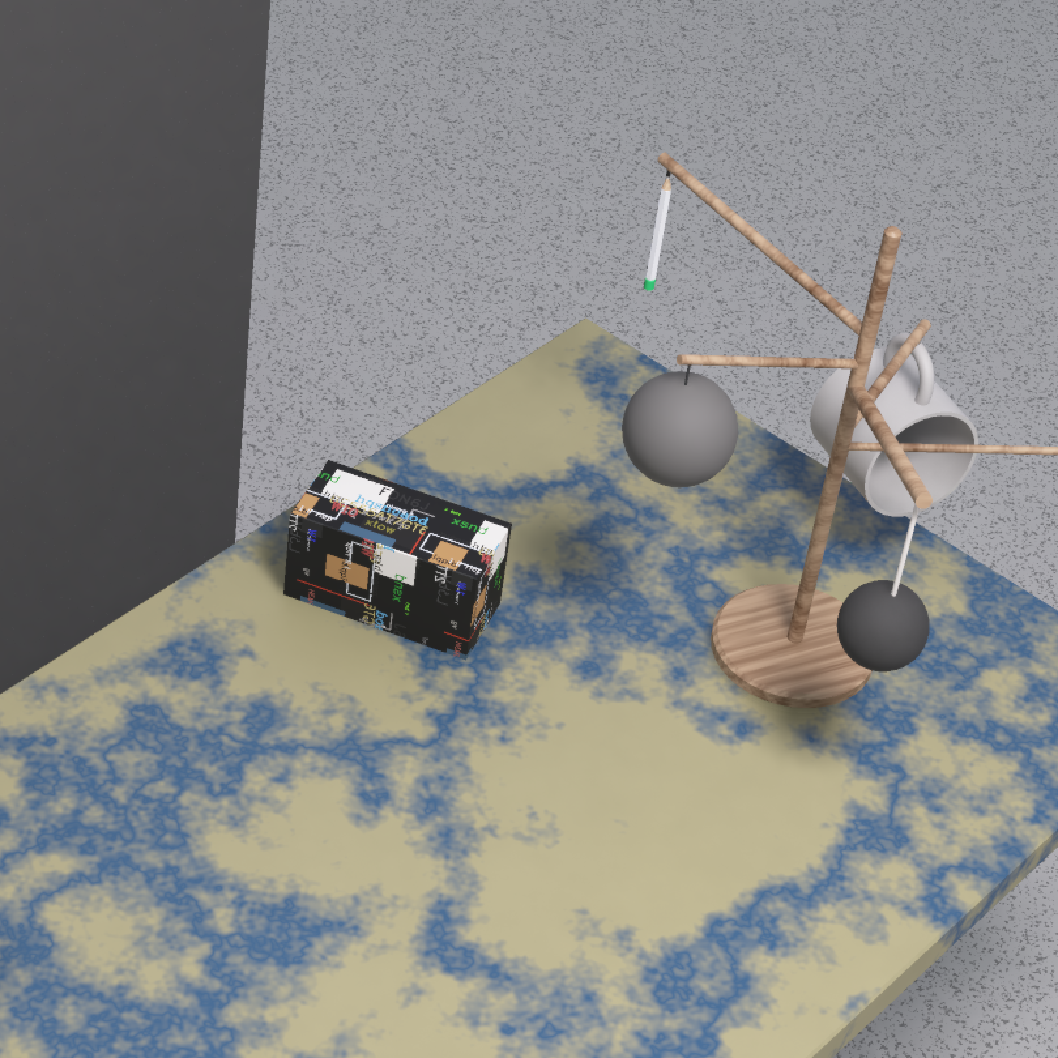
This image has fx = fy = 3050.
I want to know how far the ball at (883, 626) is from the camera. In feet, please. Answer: Roughly 6.1 feet
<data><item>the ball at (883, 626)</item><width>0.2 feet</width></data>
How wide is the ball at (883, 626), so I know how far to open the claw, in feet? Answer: 0.2 feet
